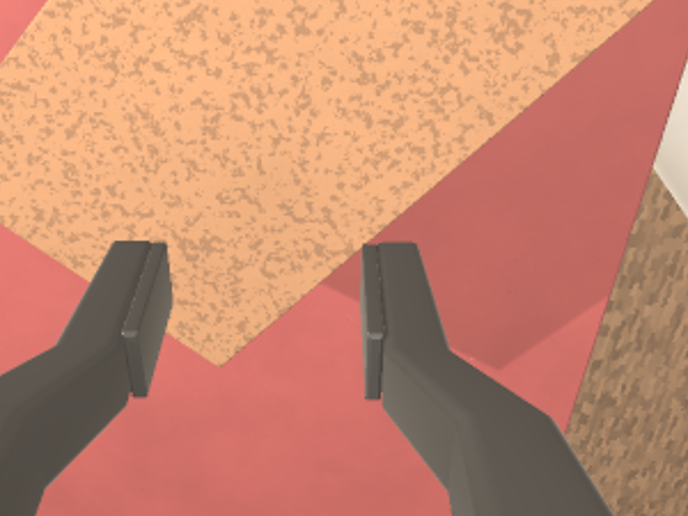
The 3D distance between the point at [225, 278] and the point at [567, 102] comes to 0.152 m.
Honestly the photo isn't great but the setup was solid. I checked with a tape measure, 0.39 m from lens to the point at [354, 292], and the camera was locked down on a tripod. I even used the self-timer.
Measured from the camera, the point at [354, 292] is 0.39 m away.
